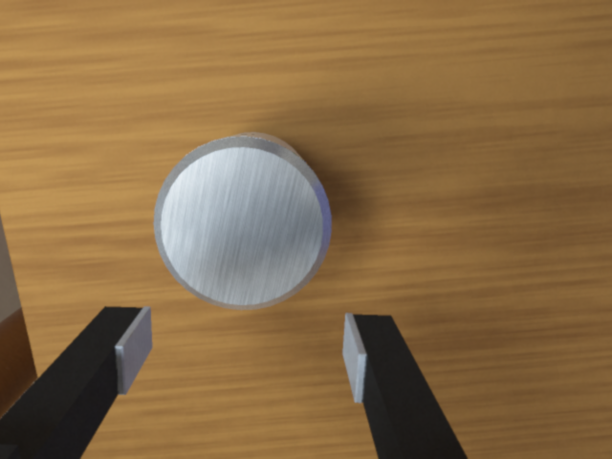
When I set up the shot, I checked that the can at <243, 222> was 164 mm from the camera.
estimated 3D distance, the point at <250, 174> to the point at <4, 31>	181 mm
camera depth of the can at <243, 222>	164 mm
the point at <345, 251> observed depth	274 mm
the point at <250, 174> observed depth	160 mm
